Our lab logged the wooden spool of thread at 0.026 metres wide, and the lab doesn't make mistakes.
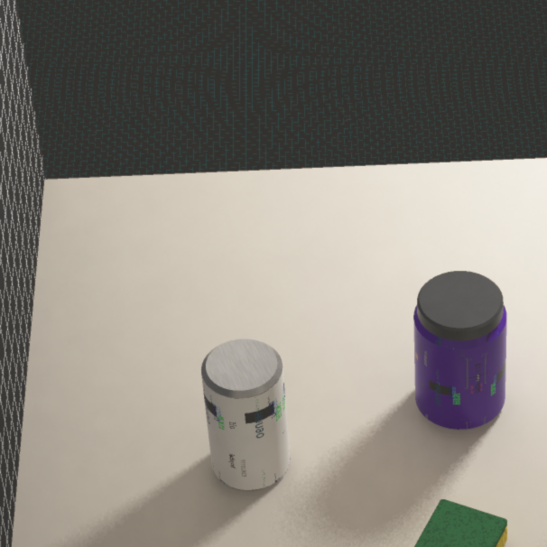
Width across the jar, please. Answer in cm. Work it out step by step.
Distance from the camera: about 196.0 cm
Endpoints: (414, 350), (505, 350)
Apparent size = 505 - 414 = 91 px
Focal length: about 2340 px
Real size = distance from the camera * apparent size / focal length = 196.0 * 91 / 2340 = 7.6 cm
